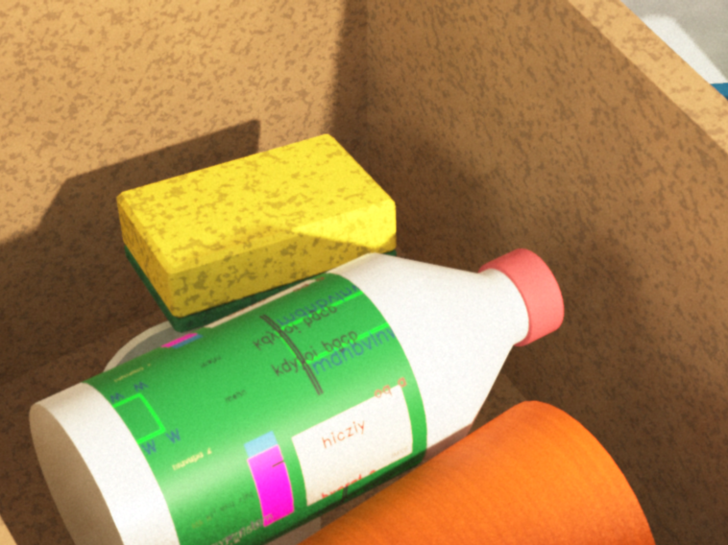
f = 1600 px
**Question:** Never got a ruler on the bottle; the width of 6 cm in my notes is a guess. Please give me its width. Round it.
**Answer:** The physical width of the bottle comes out to 7 cm.

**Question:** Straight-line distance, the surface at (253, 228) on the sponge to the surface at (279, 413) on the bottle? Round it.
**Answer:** A string stretched from the surface at (253, 228) on the sponge to the surface at (279, 413) on the bottle would measure 12 cm.

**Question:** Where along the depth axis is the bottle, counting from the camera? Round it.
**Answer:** The bottle is at a depth of 46 cm.

